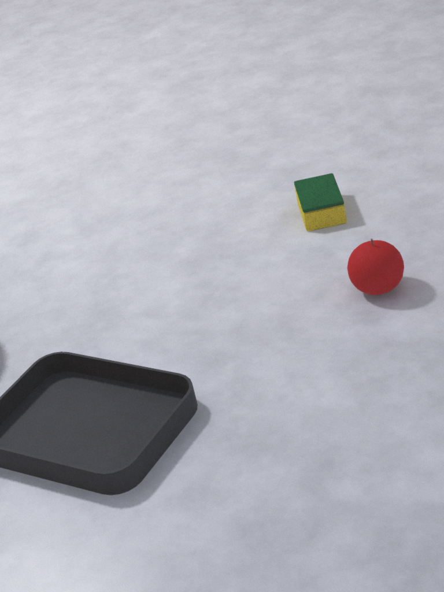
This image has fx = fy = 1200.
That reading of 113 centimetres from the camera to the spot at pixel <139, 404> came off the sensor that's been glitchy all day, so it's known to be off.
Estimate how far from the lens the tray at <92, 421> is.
Roughly 150 centimetres.
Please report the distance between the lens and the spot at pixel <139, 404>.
Roughly 151 centimetres.
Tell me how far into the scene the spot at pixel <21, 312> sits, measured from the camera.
Roughly 175 centimetres.
